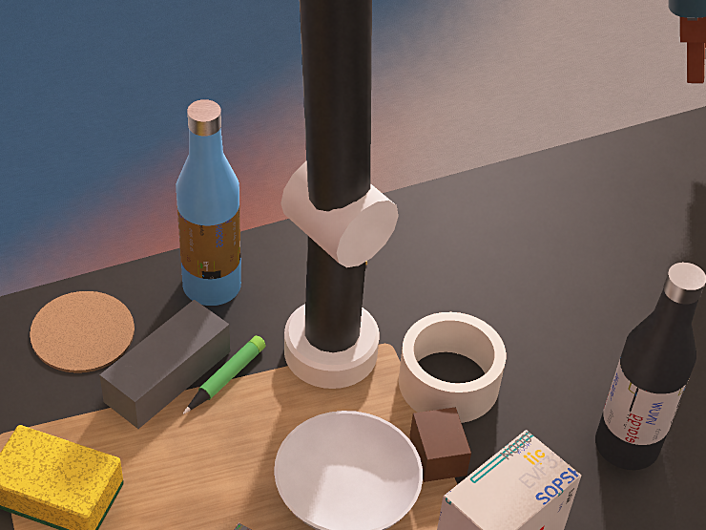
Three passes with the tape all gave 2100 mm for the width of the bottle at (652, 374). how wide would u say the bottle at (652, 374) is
I think there's been a mix-up: it looks like 59 mm, not 2100 mm.

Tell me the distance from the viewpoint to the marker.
approx. 1259 mm

